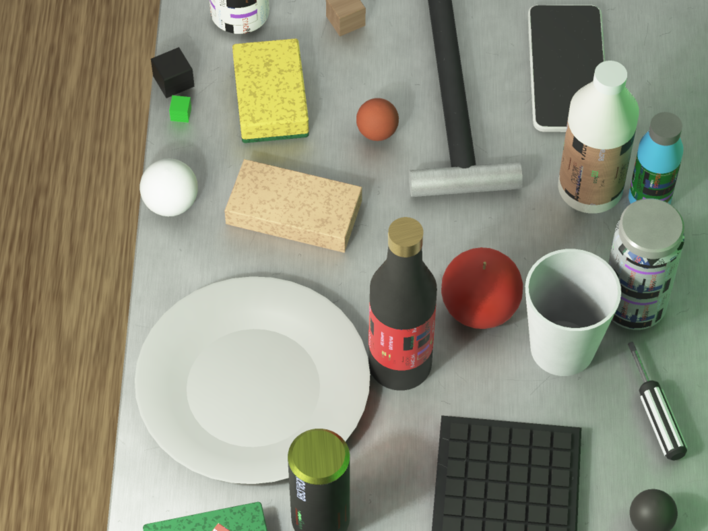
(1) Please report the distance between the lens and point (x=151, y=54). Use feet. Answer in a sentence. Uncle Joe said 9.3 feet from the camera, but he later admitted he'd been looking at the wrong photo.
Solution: That's 10.2 feet.
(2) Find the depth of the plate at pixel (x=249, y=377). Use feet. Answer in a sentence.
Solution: The depth is 6.3 feet.
